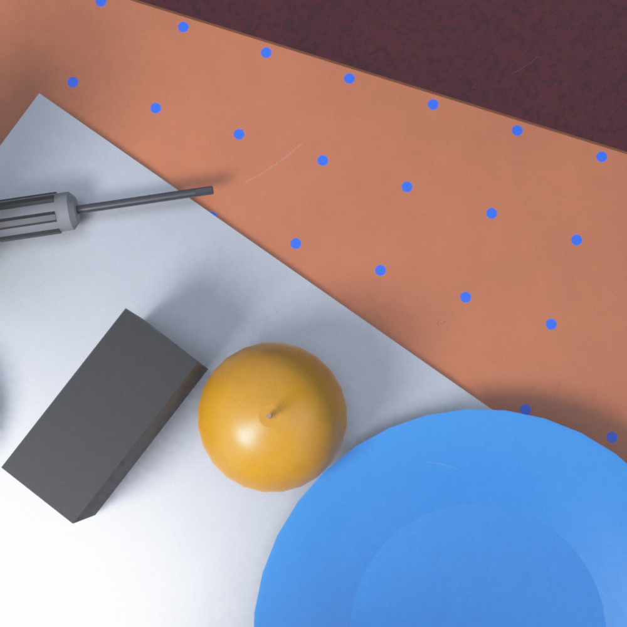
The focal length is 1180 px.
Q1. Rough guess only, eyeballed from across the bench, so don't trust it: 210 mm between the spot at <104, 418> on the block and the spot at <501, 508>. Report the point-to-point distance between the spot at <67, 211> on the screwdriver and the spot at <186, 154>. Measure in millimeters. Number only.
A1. 76

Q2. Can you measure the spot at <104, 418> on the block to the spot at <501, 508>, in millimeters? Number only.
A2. 219

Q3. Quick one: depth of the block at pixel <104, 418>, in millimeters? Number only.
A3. 590

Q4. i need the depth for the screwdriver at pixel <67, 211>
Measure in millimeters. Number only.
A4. 638

